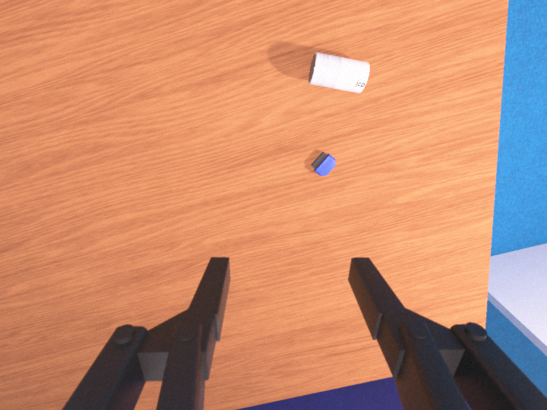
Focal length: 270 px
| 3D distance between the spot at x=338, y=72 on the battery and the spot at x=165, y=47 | 19.6 centimetres |
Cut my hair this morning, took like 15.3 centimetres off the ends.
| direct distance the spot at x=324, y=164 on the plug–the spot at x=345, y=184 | 4.9 centimetres |
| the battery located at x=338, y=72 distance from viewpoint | 29.8 centimetres |
